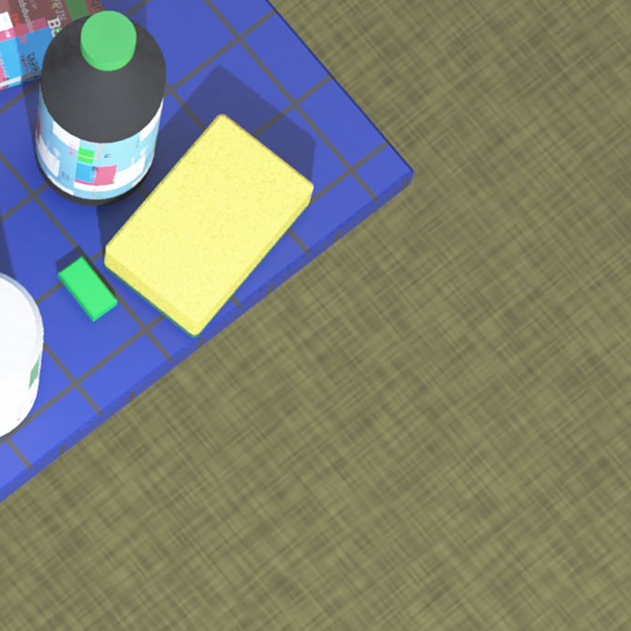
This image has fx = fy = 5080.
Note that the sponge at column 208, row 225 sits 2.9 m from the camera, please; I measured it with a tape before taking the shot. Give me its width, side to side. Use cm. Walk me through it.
Distance from the camera ≈ 290.0 cm, as given
Edges: (159, 184), (256, 266)
Size in the image = √((256 - 159)² + (266 - 184)²) = 127 px
Actual size = distance from the camera × size in the image / focal length = 290.0 × 127 / 5080 = 7.2 cm
